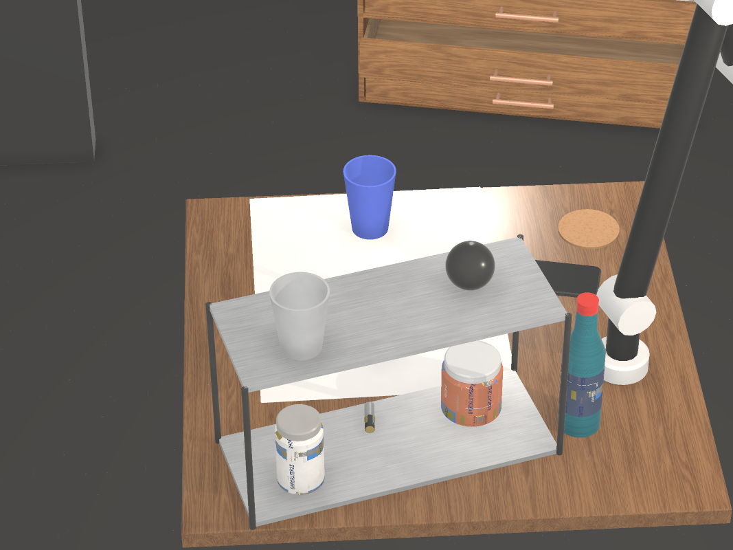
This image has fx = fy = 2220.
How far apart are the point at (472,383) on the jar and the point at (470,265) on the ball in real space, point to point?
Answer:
0.22 m
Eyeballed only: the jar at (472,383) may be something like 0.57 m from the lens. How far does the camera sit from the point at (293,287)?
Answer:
2.88 m
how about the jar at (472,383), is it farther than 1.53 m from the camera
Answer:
Yes
